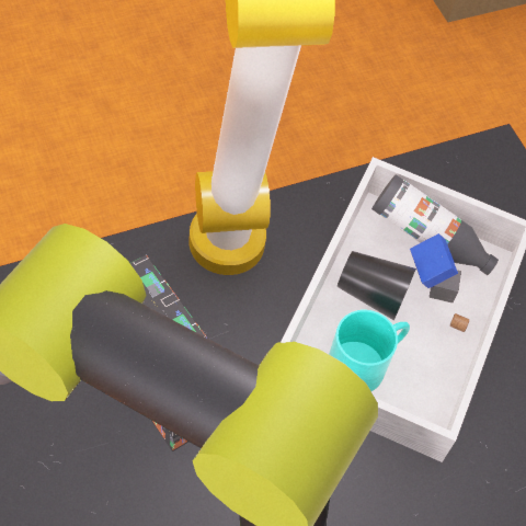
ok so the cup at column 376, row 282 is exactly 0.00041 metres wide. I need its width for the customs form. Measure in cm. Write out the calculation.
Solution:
0.00041 metres can't be right, so I'll go by the picture.
Depth ≈ 148.1 cm
Edges: (344, 268), (404, 294)
Apparent span = √((404 − 344)² + (294 − 268)²) = 65 px
Focal length ≈ 1060 px
Physical span = depth × apparent span ÷ focal length = 148.1 × 65 ÷ 1060 = 9.1 cm
